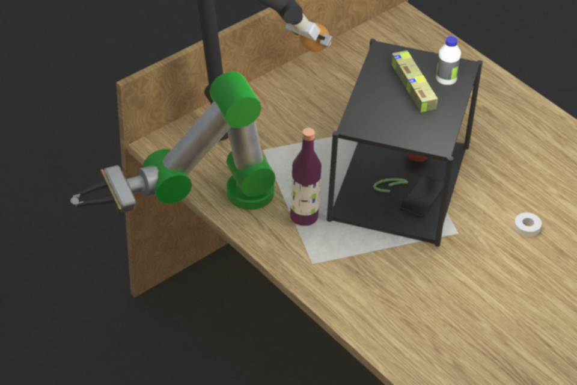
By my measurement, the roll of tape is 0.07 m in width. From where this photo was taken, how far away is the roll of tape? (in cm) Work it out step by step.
Real size = 7.0 cm (from the question)
Edge pixels: (514, 224), (541, 224)
Apparent size = 541 - 514 = 27 px
Focal length ≈ 1440 px
Depth = focal length * real size / apparent size = 1440 * 7.0 / 27 = 373.3 cm
